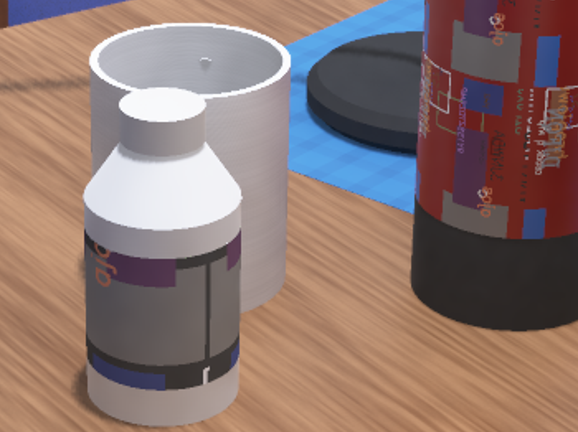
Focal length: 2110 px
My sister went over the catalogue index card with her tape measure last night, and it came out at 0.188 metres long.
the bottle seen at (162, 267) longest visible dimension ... 0.121 metres
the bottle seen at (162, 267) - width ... 0.055 metres
